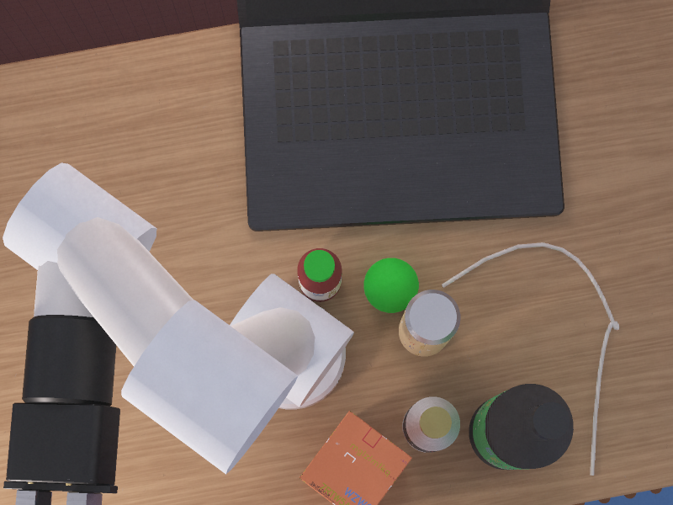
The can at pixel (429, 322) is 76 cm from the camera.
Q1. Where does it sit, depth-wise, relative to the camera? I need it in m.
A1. 0.76m

